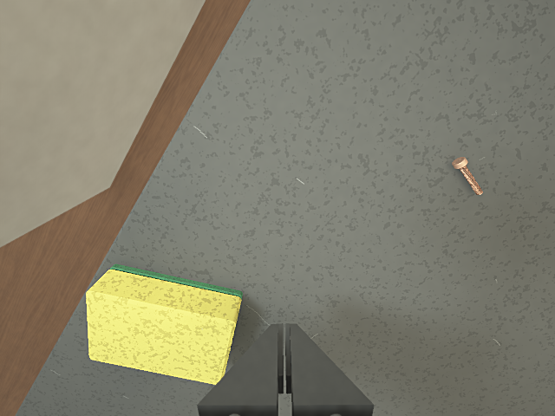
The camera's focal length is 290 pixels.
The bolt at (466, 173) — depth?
About 17.3 centimeters
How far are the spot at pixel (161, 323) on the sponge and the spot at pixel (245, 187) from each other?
About 10.9 centimeters
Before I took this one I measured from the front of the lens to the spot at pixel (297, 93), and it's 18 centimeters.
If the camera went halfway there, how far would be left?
9 centimeters
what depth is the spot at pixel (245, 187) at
About 20.6 centimeters
